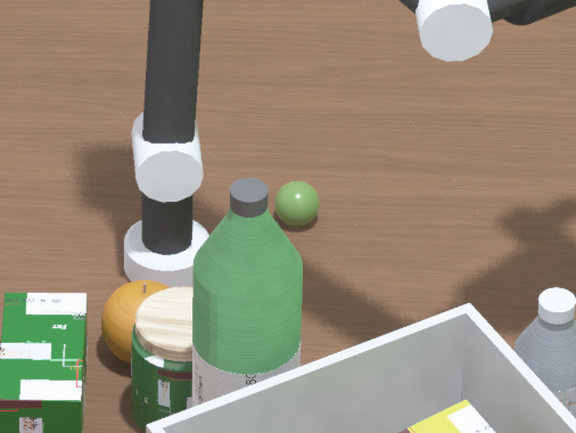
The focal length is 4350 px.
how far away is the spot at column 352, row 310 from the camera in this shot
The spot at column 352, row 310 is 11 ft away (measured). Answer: 11 ft
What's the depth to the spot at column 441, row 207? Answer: about 11.3 ft
